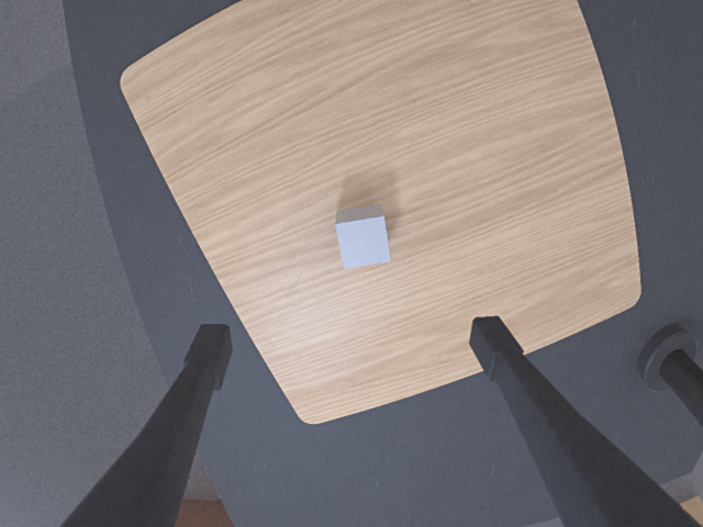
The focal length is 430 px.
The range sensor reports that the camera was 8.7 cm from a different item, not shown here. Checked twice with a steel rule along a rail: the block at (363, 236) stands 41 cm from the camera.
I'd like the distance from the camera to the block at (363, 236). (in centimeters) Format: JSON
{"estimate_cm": 41}

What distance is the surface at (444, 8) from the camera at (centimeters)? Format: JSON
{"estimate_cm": 37}

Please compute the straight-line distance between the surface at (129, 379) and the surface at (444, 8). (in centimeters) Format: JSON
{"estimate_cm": 217}

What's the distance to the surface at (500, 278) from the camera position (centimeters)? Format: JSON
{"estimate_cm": 48}

